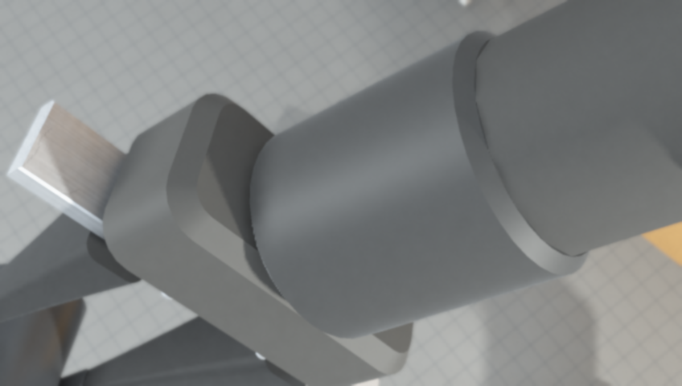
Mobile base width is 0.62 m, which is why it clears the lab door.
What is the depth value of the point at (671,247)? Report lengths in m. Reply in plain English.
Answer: About 0.668 m from the camera.
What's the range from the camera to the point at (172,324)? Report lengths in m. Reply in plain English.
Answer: Approximately 0.669 m.
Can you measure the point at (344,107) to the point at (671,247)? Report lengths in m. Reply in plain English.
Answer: Estimated: 0.547 m.
